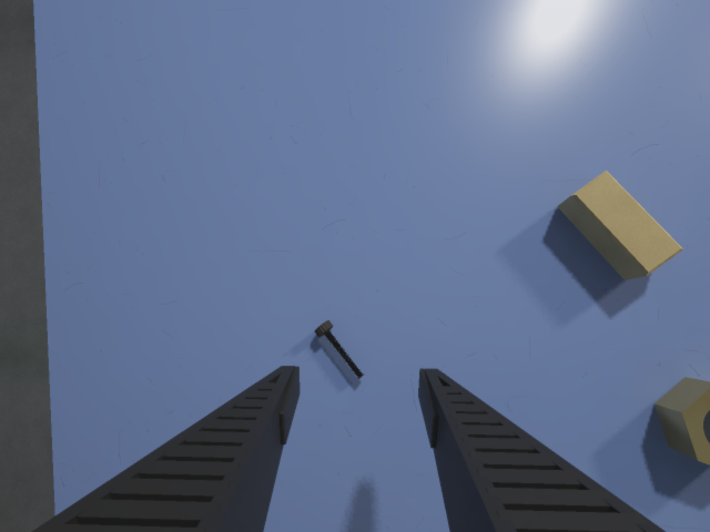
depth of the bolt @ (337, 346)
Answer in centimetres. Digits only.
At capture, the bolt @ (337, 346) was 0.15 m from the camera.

15

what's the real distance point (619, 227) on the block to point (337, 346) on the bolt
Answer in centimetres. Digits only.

11.6

